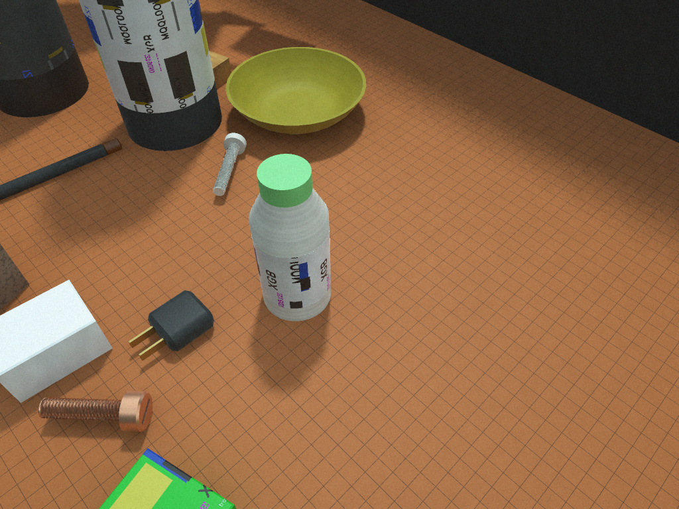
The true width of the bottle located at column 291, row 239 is 0.045 m.
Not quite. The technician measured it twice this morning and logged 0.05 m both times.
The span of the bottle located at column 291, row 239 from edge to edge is 0.05 m.
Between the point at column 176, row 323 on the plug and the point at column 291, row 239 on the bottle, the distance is 0.112 m.
